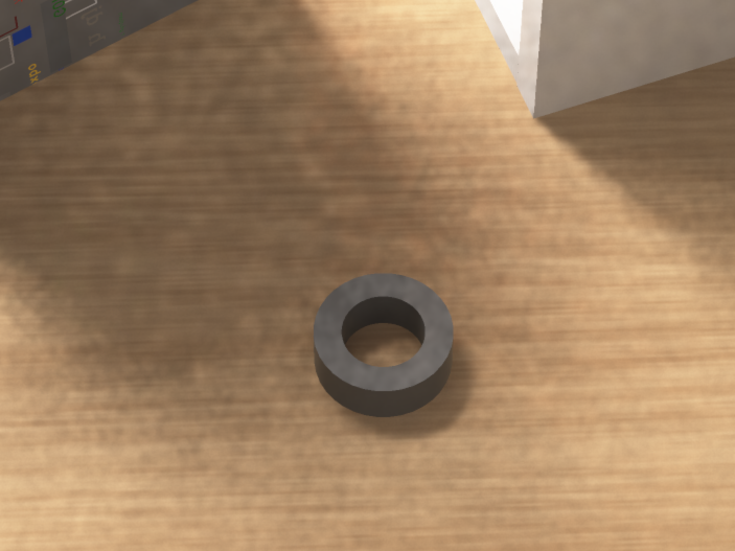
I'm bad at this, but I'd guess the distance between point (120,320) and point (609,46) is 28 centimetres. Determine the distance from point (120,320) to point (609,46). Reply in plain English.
A string stretched from point (120,320) to point (609,46) would measure 22.4 centimetres.

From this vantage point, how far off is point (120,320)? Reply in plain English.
The depth of point (120,320) is 114.5 centimetres.

